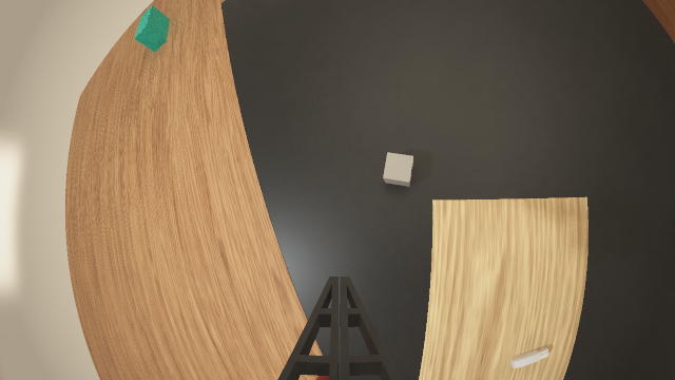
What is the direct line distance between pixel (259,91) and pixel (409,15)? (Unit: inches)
Approximately 10.5 inches

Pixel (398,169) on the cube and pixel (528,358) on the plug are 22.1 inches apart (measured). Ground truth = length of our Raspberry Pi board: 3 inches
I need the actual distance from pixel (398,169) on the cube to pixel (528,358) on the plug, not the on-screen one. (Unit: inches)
22.1 inches

